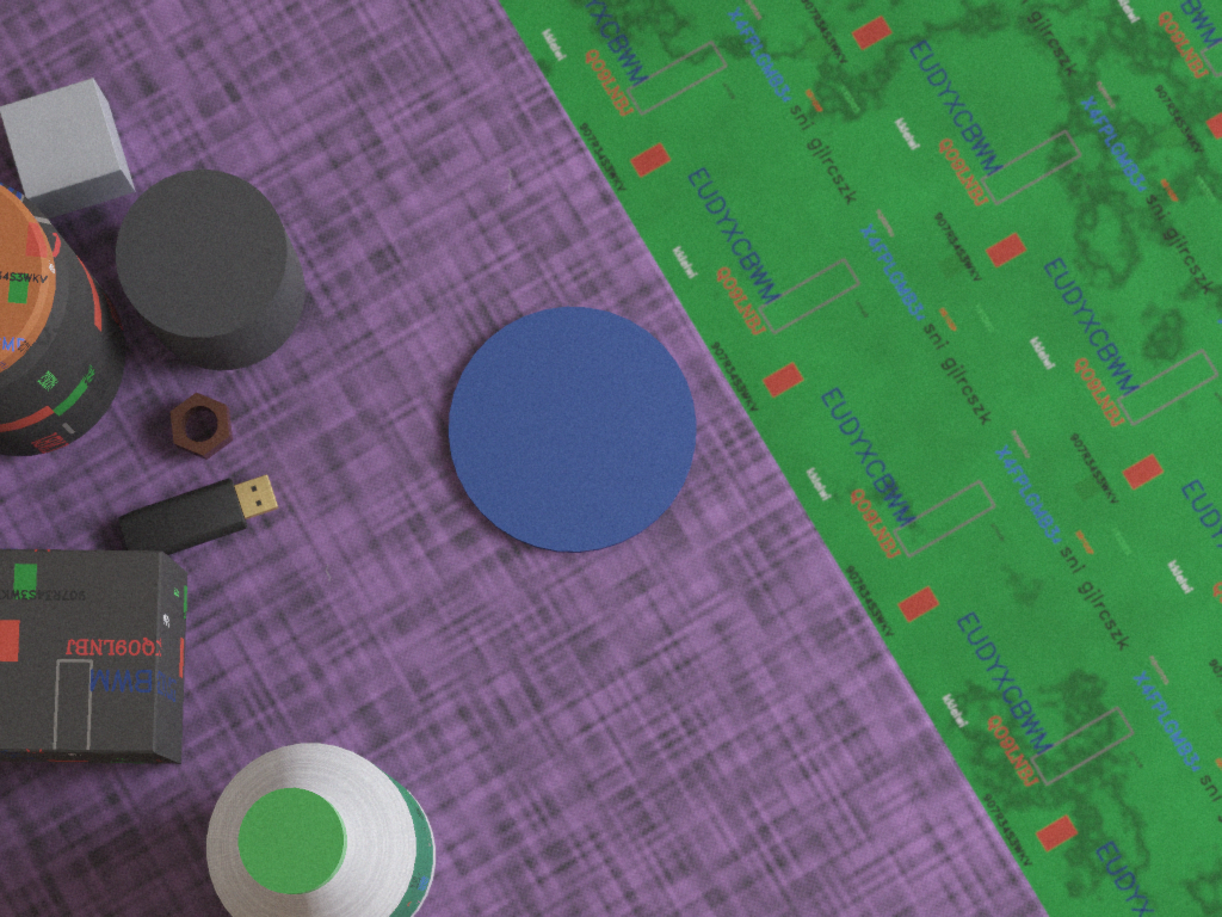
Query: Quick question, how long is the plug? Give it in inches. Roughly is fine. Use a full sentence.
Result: Along its longest axis, the plug measures 2 inches.
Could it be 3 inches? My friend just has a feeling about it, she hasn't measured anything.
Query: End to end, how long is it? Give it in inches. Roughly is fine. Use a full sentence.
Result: The longest visible dimension of the plug is 2 inches.
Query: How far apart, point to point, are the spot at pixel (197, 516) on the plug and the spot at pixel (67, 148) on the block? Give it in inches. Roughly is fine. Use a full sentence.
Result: As the crow flies, the spot at pixel (197, 516) on the plug to the spot at pixel (67, 148) on the block is 5 inches.
